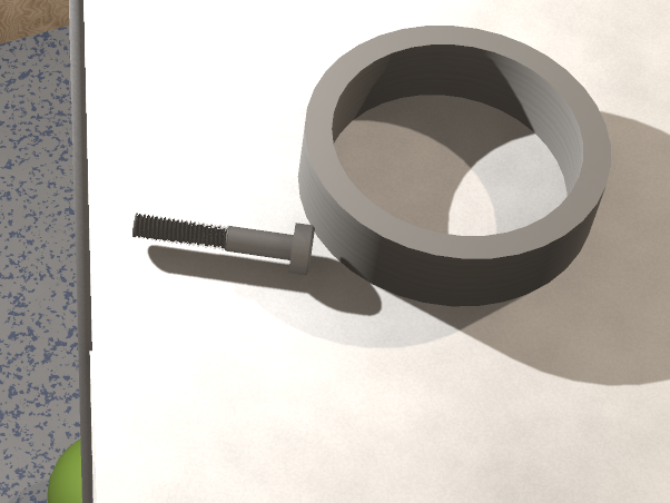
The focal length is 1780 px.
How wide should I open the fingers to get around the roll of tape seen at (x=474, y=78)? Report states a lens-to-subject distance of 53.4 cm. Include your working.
Distance from the camera = 53.4 cm (as stated)
Edges: (304, 129), (599, 202)
Size in the image = sqrt((599 - 304)^2 + (202 - 129)^2) = 304 px
Physical size = distance from the camera * size in the image / focal length = 53.4 * 304 / 1780 = 9.1 cm
